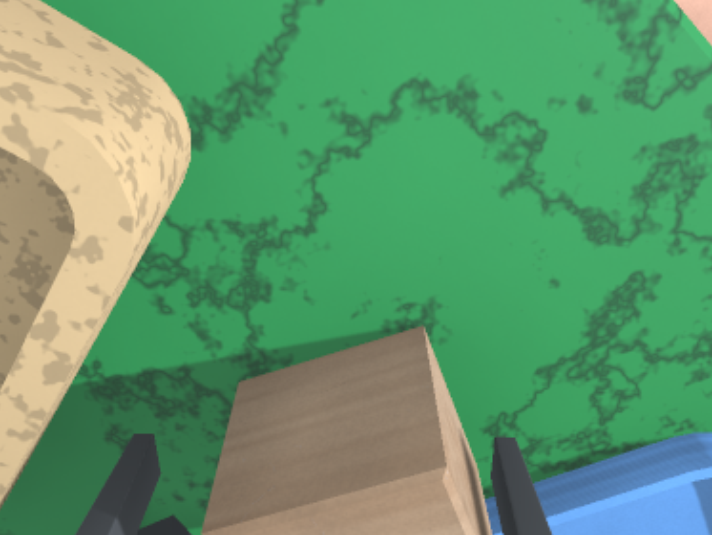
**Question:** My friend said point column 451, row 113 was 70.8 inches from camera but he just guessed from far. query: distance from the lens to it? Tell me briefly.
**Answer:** 4.7 inches, roughly.

